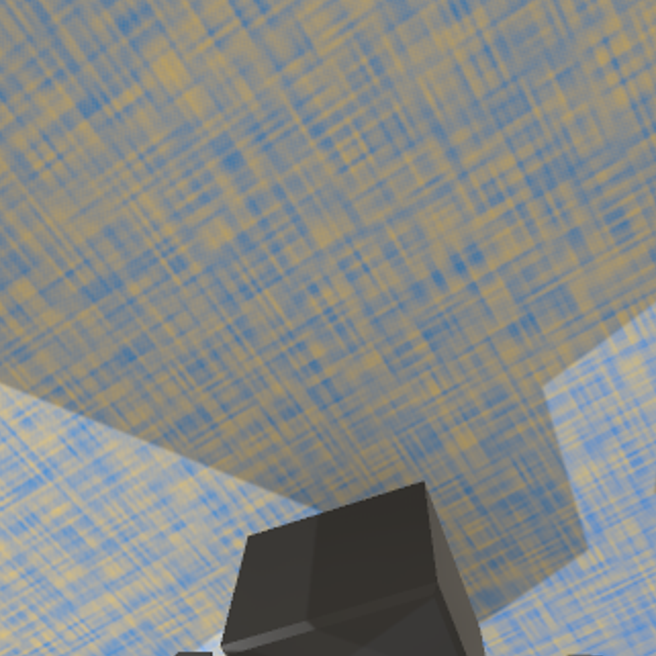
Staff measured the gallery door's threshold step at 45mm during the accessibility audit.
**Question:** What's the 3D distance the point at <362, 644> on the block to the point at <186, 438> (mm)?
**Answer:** 45mm

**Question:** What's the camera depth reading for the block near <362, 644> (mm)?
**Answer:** 103mm

